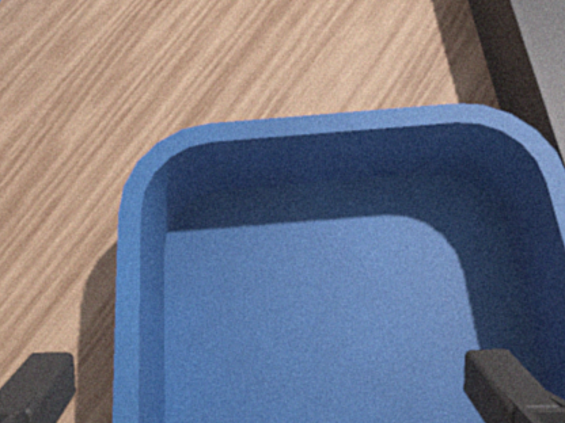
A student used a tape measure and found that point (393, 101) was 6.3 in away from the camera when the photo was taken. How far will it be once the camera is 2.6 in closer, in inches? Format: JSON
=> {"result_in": 3.7}
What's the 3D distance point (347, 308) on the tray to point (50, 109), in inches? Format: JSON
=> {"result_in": 3.6}
